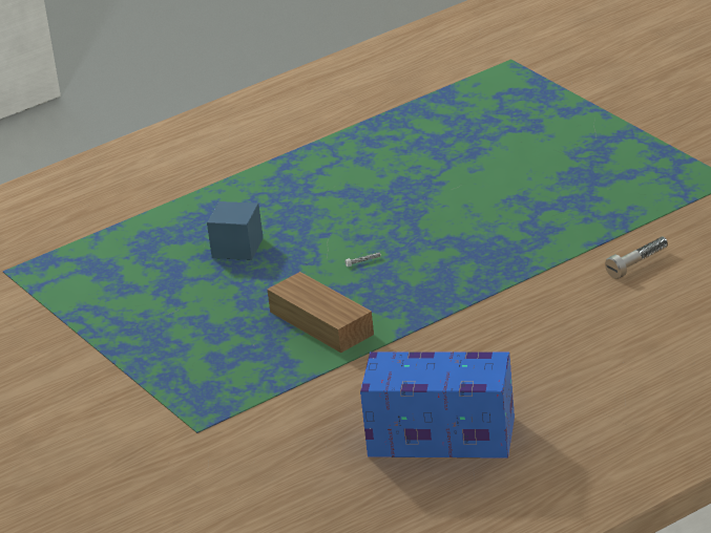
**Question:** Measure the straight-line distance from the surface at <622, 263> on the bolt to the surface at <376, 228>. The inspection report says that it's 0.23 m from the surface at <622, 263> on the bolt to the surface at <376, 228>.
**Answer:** You said it's 0.23 m.

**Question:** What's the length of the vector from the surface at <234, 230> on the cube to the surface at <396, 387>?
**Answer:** 0.33 m

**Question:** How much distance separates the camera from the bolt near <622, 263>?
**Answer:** The camera is 2.13 m from the bolt near <622, 263>.

